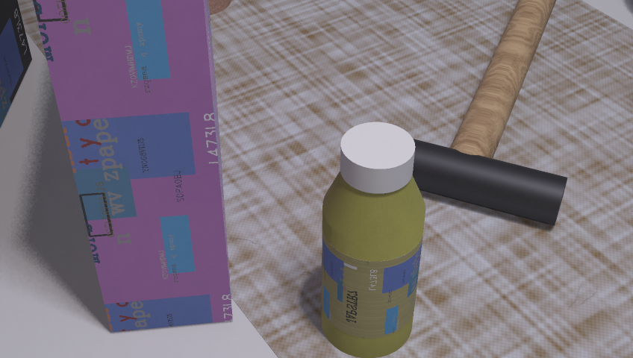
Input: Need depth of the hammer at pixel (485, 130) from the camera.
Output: 50.4 cm
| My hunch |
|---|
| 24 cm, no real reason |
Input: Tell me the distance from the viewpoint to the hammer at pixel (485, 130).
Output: 50.4 cm
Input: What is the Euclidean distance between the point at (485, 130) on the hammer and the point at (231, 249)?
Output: 15.9 cm
